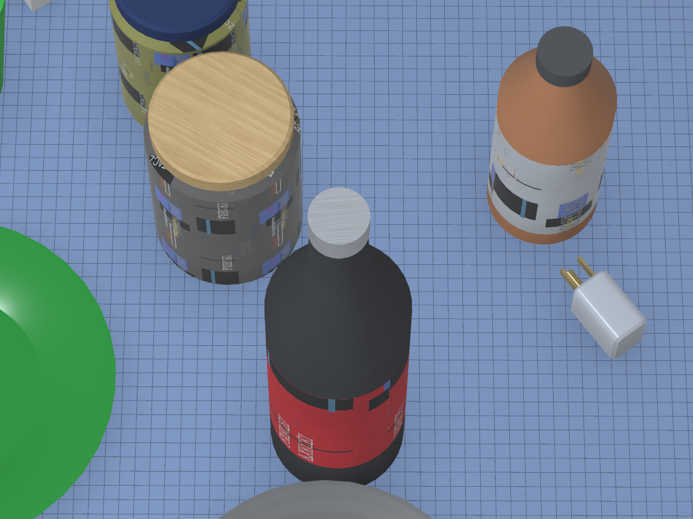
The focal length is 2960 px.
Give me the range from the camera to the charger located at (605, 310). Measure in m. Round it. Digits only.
1.7
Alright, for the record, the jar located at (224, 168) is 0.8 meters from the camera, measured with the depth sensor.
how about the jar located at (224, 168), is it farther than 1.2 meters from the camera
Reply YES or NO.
NO.
